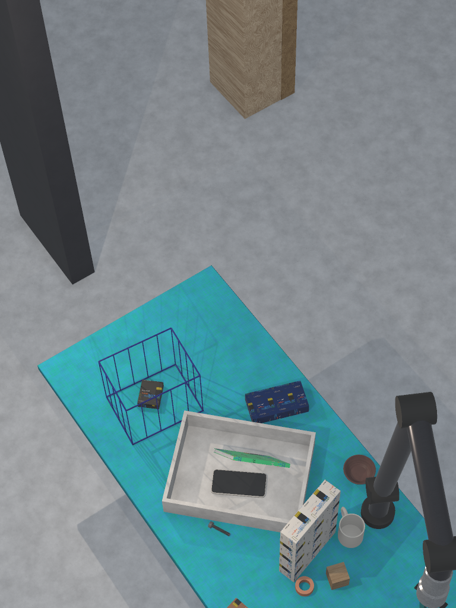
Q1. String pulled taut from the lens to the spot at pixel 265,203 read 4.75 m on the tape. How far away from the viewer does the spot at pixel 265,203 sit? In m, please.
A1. 4.75 m.

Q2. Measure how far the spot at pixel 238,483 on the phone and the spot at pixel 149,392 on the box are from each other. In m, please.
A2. 0.39 m.

